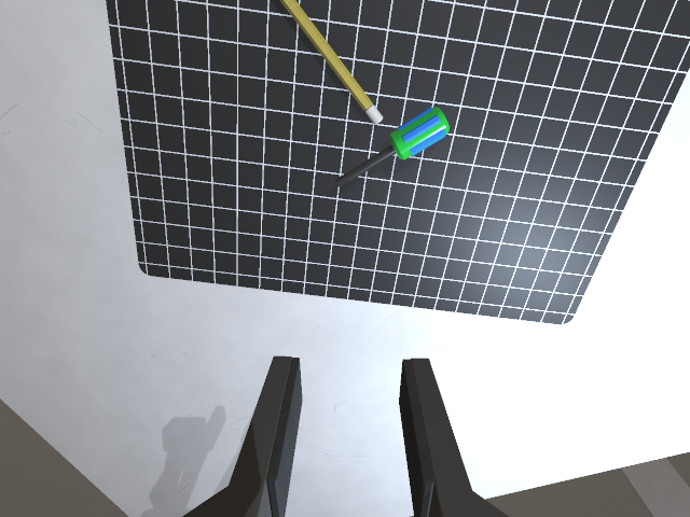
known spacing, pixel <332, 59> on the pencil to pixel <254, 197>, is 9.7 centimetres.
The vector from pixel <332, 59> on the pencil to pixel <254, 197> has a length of 9.7 centimetres.
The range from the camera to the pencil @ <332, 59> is 21.1 centimetres.
